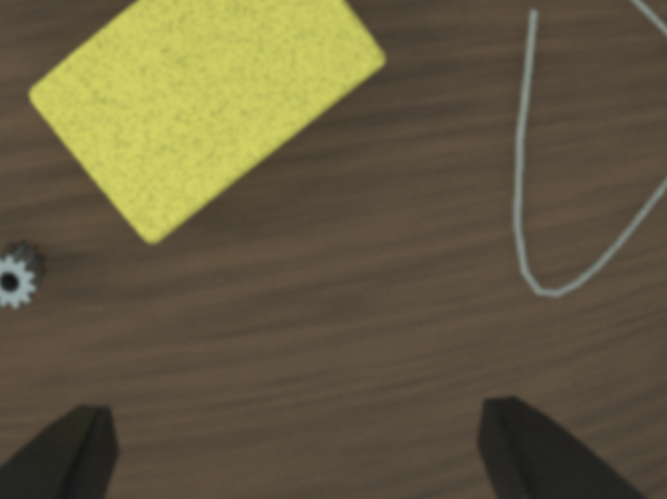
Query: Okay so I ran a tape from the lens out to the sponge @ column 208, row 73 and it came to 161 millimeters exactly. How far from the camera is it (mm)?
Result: 161
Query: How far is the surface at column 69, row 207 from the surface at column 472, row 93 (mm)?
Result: 131
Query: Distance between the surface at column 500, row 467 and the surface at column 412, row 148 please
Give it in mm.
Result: 131
